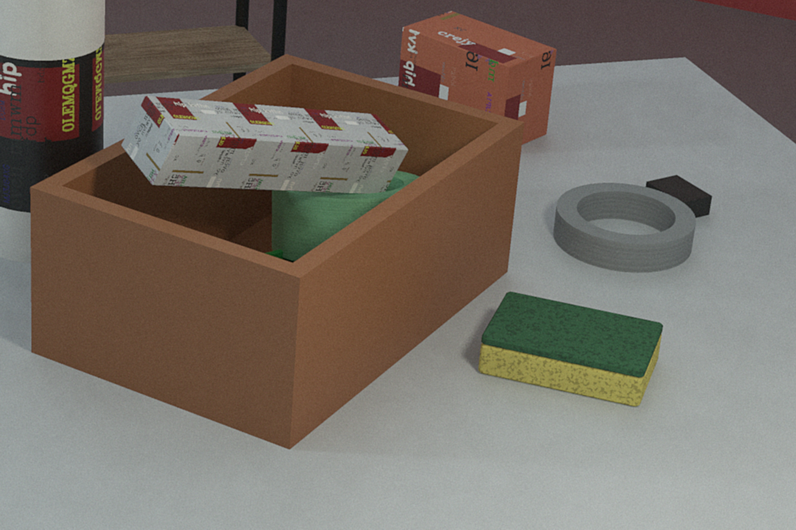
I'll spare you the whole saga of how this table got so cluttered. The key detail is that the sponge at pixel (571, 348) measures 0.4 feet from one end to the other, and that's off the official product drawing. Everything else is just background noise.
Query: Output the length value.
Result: Using the given value, 0.4 feet.
